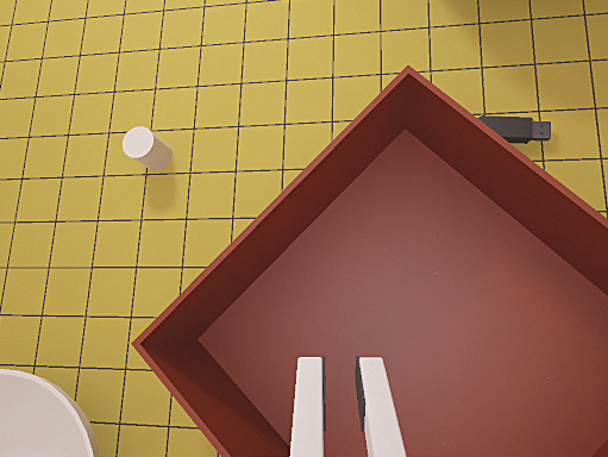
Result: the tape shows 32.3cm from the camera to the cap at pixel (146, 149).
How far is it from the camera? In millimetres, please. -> Using the given value, 323 millimeters.
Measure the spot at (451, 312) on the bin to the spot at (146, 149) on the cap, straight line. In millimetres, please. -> It comes to 245 millimeters.
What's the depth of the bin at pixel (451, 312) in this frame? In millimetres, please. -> 280 millimeters.
